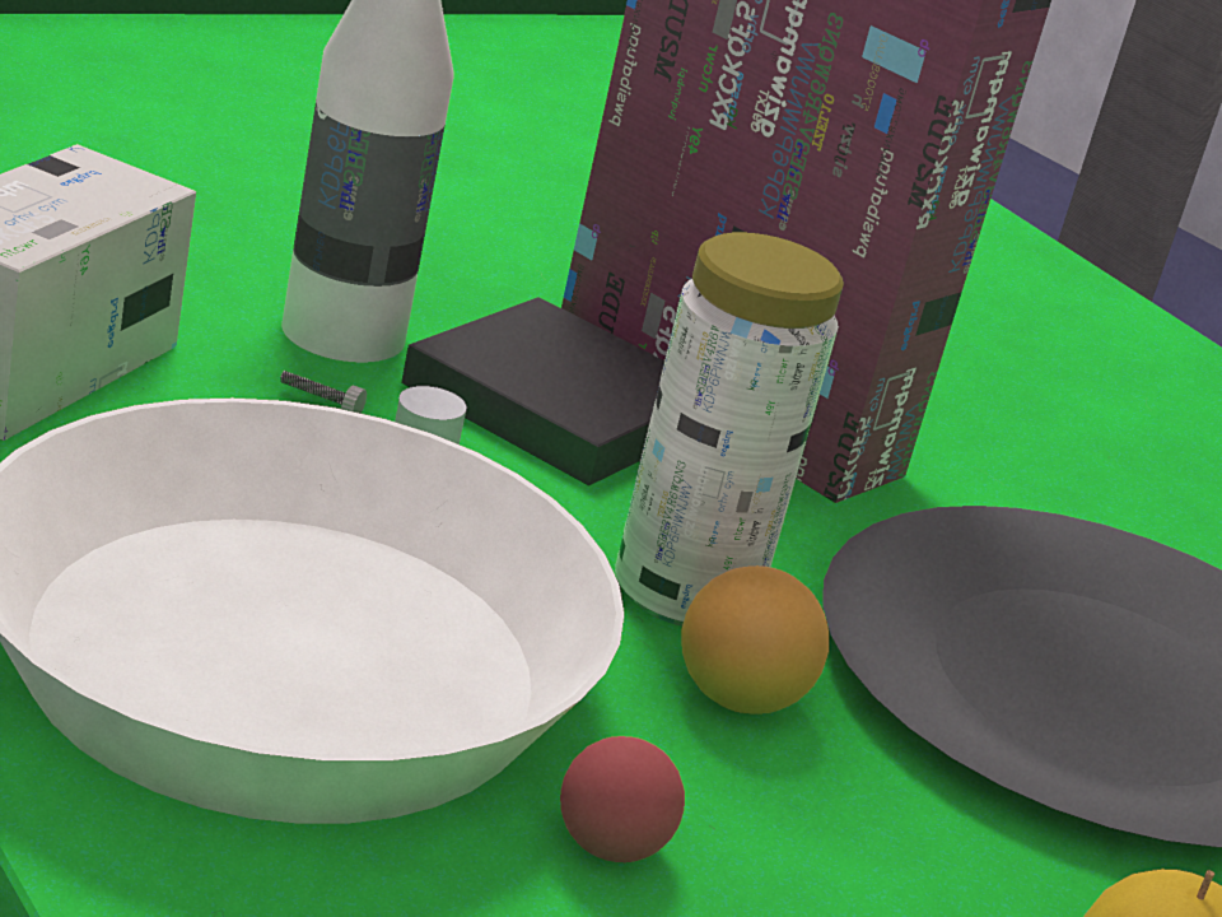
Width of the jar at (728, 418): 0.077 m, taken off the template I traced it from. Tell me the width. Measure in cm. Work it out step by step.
True size = 7.7 cm (your figure)
Answer: 7.7 cm
